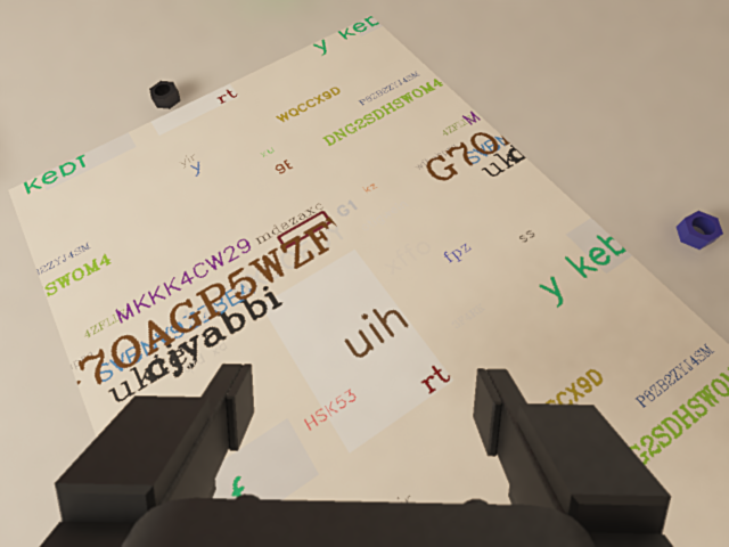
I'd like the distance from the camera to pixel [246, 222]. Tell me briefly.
21 cm.
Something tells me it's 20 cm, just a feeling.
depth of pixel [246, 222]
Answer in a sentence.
It's about 21 cm away.
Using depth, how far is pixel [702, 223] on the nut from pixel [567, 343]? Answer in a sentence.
My estimate is 8 cm.
